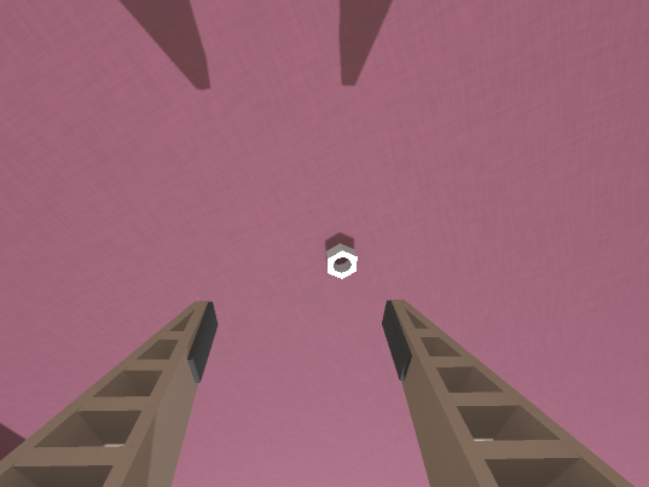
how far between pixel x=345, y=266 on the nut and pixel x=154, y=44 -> Roughly 0.158 m.
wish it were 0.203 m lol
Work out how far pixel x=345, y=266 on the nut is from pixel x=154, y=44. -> It comes to 0.158 m.
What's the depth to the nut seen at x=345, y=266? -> The camera is 0.201 m from the nut seen at x=345, y=266.
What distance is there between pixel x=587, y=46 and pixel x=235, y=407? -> My estimate is 0.361 m.
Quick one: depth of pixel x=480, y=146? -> Approximately 0.175 m.
